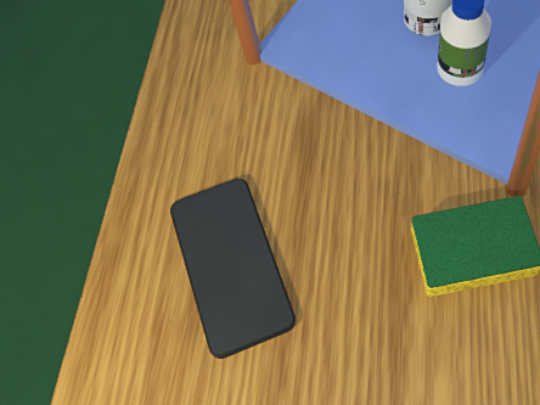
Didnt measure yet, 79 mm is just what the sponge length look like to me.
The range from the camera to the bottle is 681 mm.
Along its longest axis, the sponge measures 106 mm.
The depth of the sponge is 626 mm.
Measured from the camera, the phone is 644 mm away.
